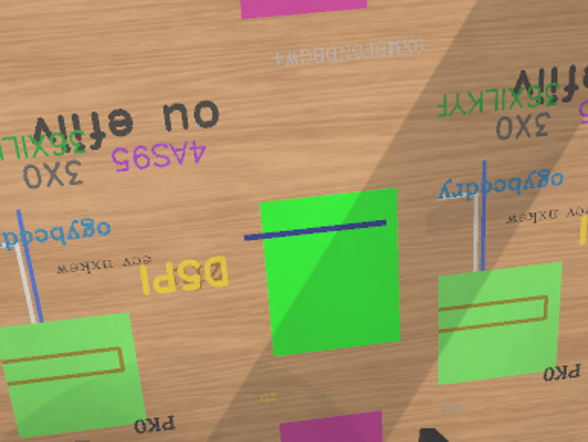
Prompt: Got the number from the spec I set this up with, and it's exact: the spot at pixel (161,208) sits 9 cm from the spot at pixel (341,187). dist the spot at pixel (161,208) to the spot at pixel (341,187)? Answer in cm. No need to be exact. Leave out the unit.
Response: 9

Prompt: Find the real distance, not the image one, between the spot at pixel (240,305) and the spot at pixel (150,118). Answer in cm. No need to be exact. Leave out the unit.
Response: 10

